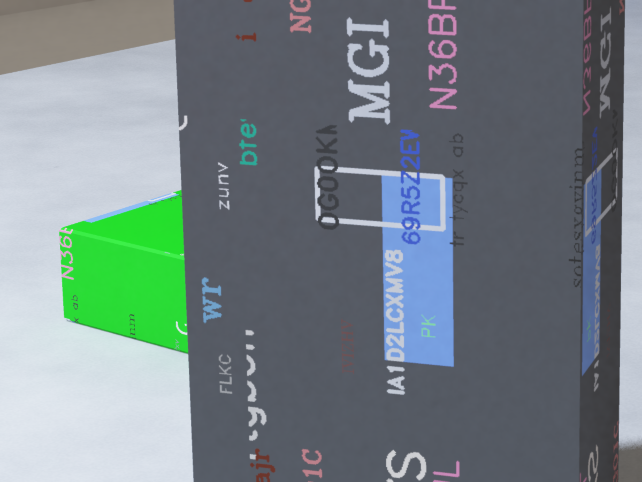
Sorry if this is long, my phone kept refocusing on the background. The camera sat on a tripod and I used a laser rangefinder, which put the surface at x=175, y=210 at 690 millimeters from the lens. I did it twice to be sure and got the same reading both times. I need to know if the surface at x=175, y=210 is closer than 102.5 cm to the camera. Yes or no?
Yes.

